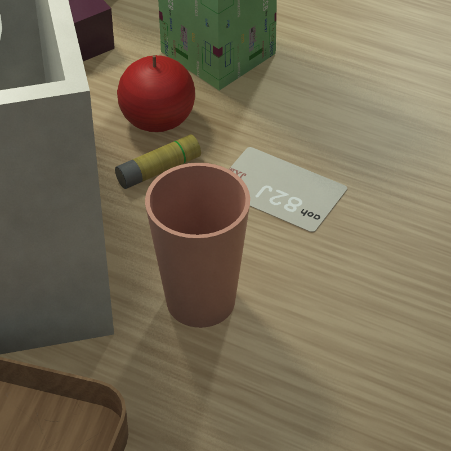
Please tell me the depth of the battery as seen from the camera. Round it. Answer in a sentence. The distance between the lens and the battery is 1.06 metres.
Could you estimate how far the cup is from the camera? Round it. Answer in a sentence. The cup has a depth from the camera of 0.9 metres.
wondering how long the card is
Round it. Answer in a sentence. Along its longest axis, the card measures 0.08 metres.
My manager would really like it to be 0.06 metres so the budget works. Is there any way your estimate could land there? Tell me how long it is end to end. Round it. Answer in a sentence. The longest visible dimension of the card is 0.08 metres.
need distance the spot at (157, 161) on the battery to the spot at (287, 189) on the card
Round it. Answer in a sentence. The spot at (157, 161) on the battery and the spot at (287, 189) on the card are 0.1 metres apart.
